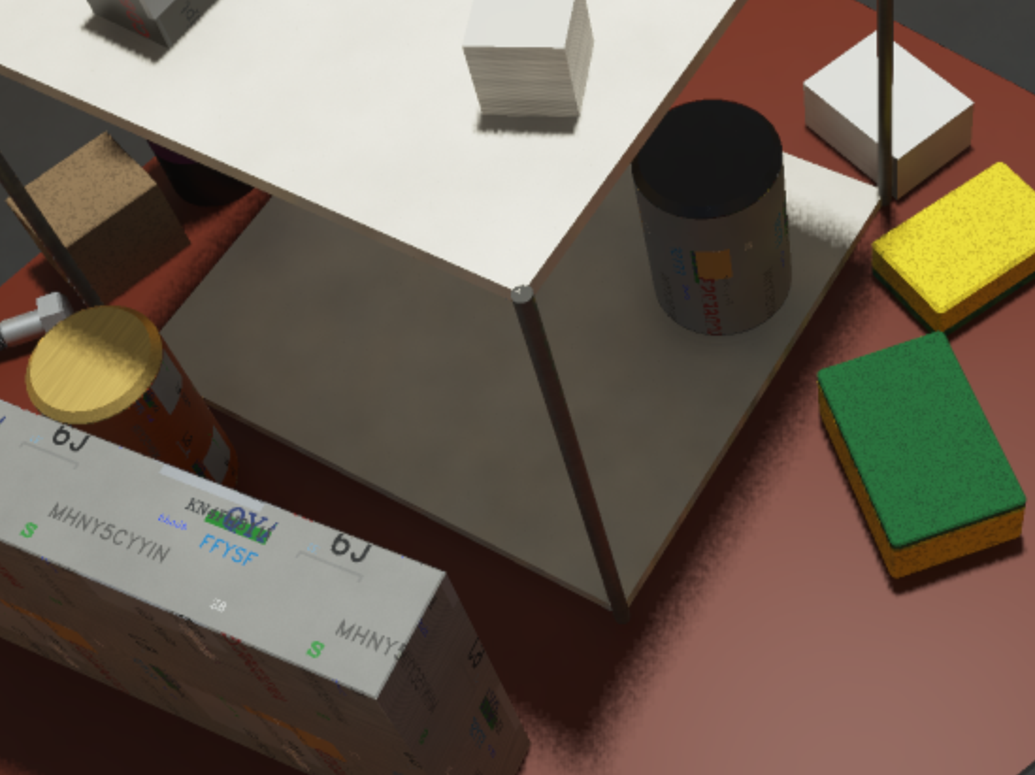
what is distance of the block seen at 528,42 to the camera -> 23.9 inches.
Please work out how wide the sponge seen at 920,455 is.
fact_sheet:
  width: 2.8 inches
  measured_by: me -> 2.8 inches.
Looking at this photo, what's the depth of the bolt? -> 36.6 inches.
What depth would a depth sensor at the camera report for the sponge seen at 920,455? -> 31.5 inches.
